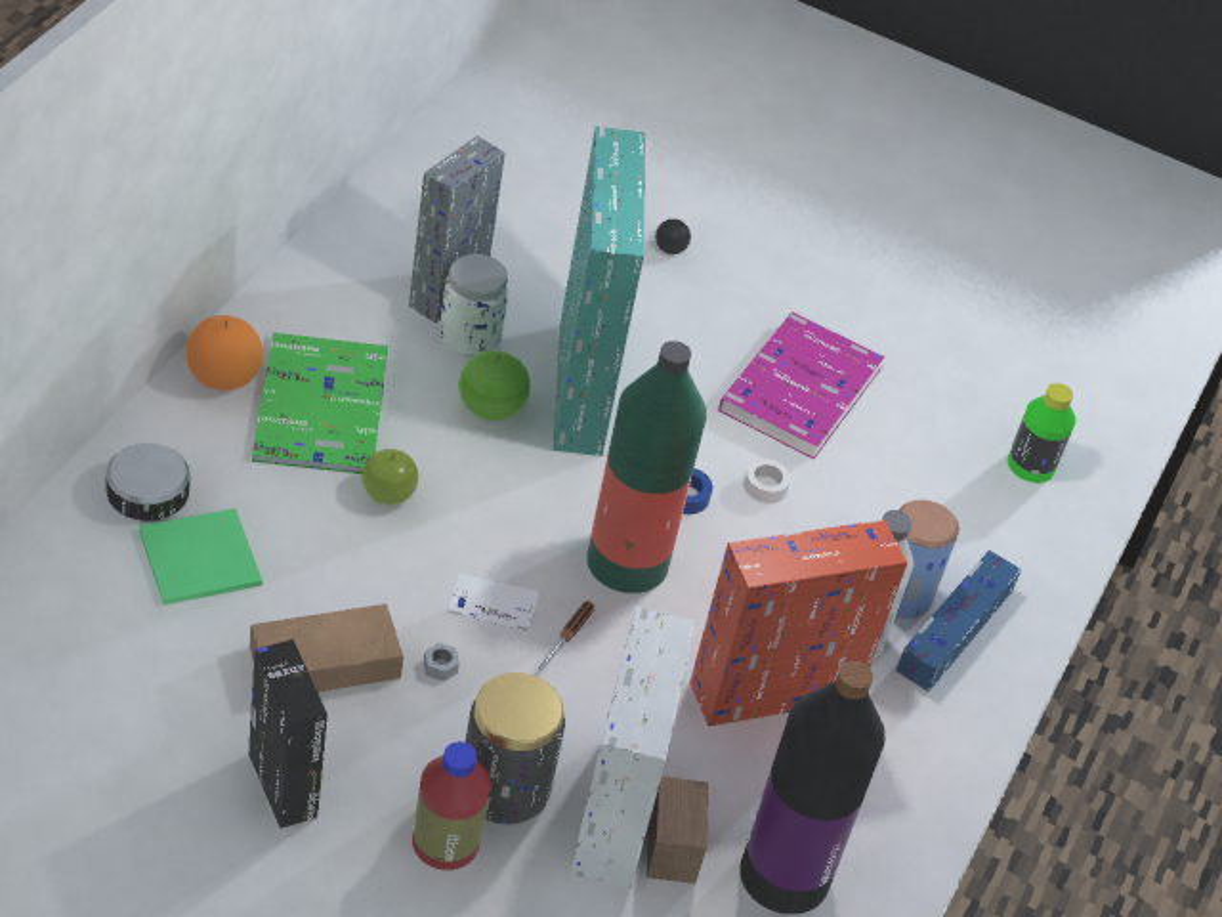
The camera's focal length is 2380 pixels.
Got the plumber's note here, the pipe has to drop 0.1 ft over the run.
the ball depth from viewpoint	9.3 ft.
